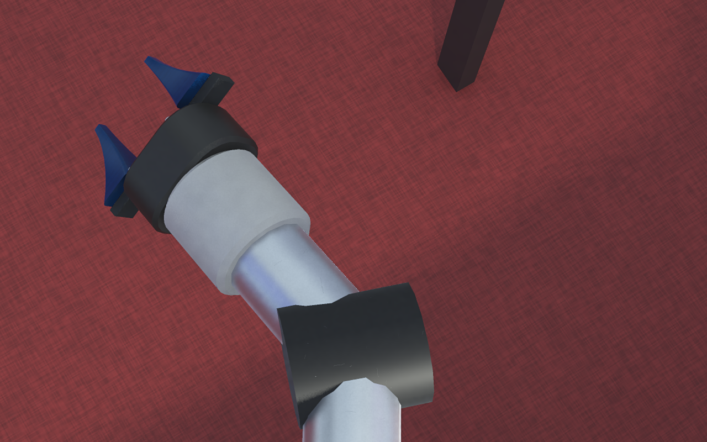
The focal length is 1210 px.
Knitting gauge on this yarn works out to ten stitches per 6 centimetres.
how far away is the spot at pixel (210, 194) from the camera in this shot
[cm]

Approximately 60.2 cm.

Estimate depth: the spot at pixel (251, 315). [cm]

I'd say 163.8 cm.

